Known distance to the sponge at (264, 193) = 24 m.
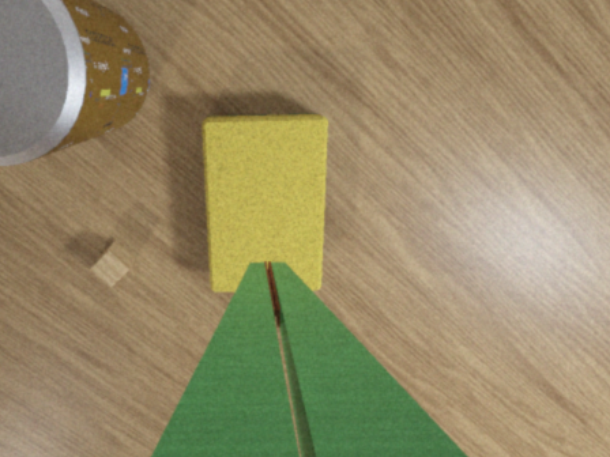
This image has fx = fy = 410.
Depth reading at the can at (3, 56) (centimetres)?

12.2 centimeters

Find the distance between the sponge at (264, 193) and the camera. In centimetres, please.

That 24 m doesn't fit this picture. I'd estimate 24 centimeters.

